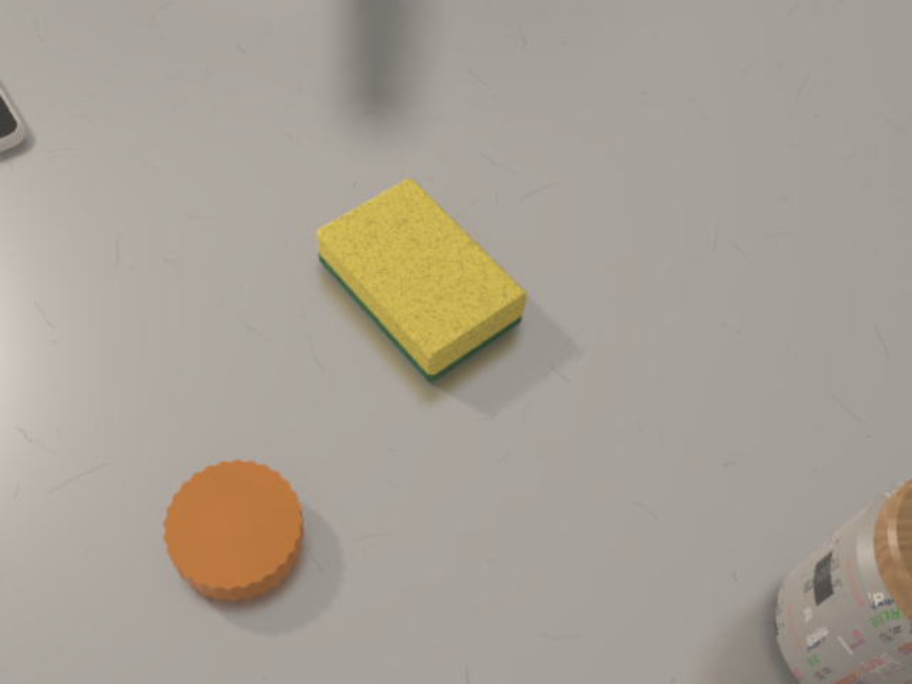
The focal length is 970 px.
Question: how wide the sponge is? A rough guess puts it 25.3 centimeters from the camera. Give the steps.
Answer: Depth: about 47.6 cm
Endpoints: (371, 319), (466, 233)
Span in pixels = sqrt((466 - 371)^2 + (319 - 233)^2) = 128 px
True span = depth * span in pixels / focal length = 47.6 * 128 / 970 = 6.3 cm
